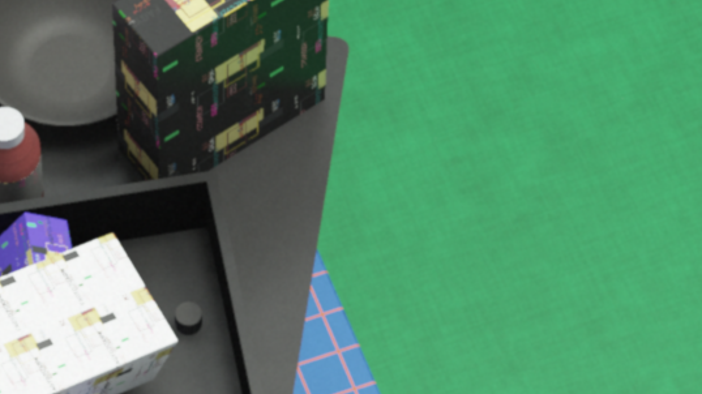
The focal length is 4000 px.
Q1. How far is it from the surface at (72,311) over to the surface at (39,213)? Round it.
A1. 14 cm

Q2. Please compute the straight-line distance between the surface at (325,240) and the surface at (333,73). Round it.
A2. 98 cm

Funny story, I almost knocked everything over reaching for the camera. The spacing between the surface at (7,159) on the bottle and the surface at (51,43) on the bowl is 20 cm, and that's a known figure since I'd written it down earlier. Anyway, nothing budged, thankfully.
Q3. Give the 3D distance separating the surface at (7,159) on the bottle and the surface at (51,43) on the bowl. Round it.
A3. 20 cm

